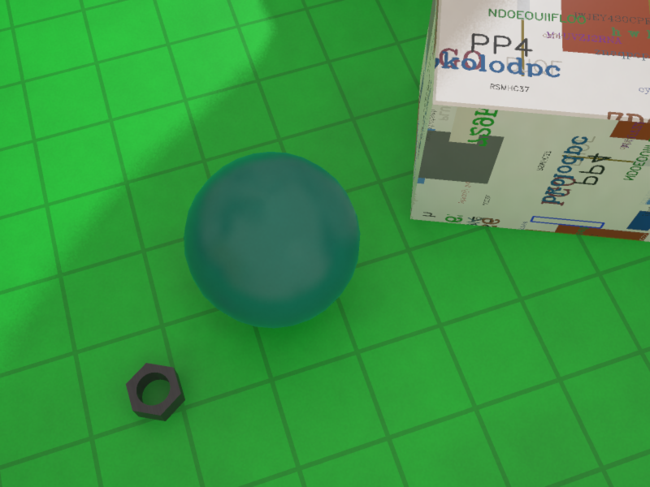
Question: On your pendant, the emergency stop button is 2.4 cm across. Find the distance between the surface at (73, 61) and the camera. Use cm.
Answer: 31.5

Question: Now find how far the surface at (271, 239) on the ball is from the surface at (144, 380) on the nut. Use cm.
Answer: 7.1

